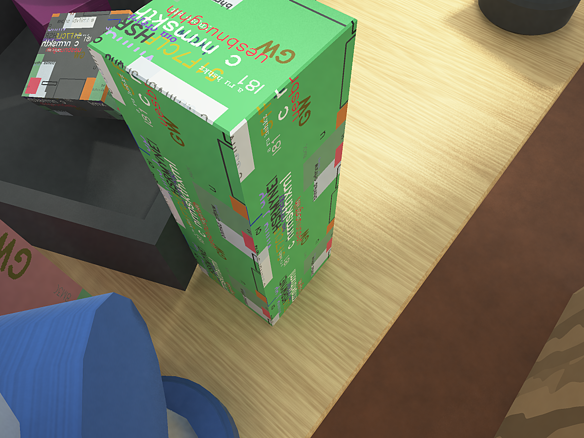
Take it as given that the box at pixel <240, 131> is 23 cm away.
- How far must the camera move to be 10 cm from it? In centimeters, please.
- 13 cm
